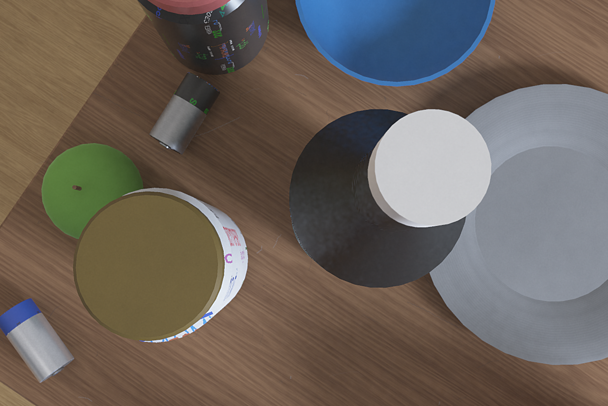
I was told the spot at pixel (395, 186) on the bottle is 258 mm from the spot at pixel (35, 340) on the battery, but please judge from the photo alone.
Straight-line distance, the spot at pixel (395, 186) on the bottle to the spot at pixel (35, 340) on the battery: 345 mm.
